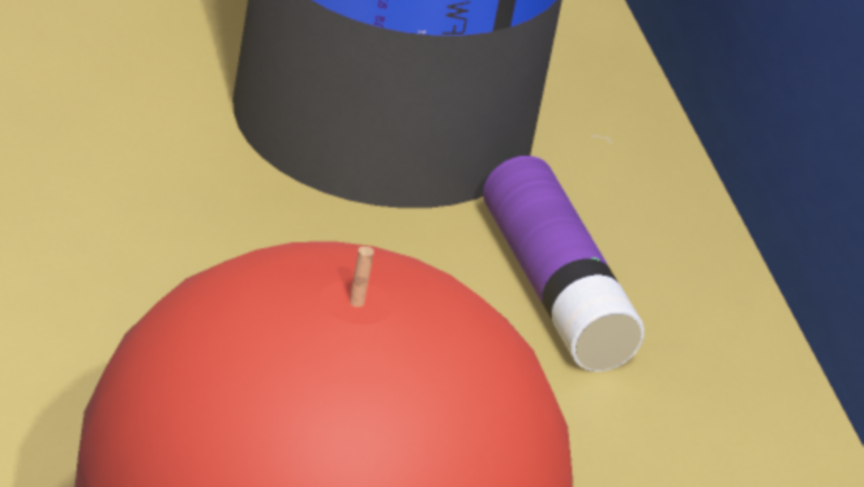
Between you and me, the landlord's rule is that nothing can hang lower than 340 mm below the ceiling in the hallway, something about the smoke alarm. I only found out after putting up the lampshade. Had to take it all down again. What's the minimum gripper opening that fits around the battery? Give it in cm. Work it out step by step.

Distance from the camera ≈ 90.5 cm
Edges: (531, 281), (594, 245)
Span in the image = √((594 − 531)² + (281 − 245)²) = 73 px
Focal length ≈ 4840 px
Physical span = distance from the camera × span in the image ÷ focal length = 90.5 × 73 ÷ 4840 = 1.4 cm
